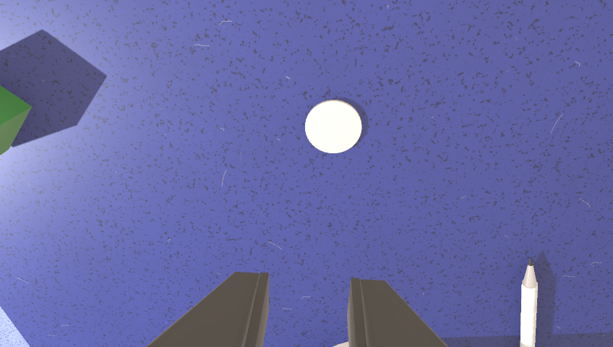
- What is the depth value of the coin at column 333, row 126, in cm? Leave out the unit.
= 19.9
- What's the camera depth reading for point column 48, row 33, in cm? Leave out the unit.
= 18.9
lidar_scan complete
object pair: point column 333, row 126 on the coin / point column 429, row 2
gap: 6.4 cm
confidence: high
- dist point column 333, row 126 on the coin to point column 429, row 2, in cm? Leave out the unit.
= 6.4
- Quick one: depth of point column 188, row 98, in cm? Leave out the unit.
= 19.9
